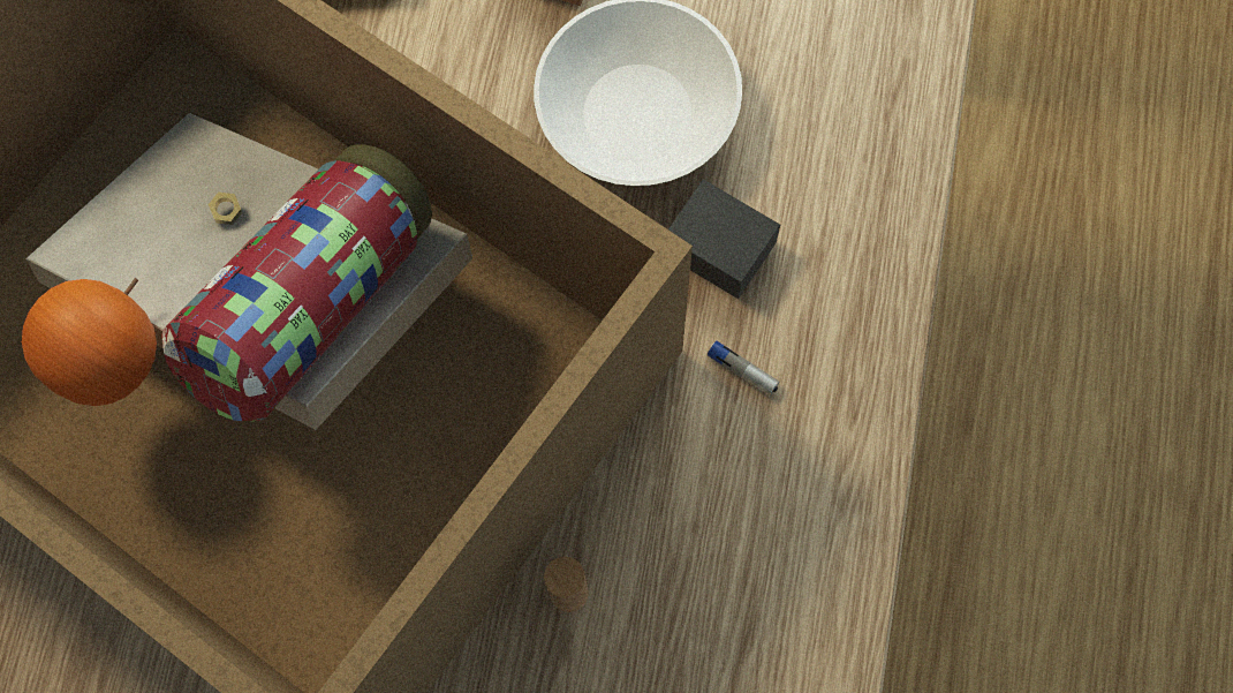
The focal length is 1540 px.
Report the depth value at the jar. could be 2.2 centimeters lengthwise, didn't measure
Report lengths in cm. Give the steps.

Actual size: about 16.3 cm
Edges: (192, 395), (411, 169)
Apparent size = sqrt((411 - 192)^2 + (395 - 169)^2) = 315 px
Distance = focal length * actual size / apparent size = 1540 * 16.3 / 315 = 79.7 cm
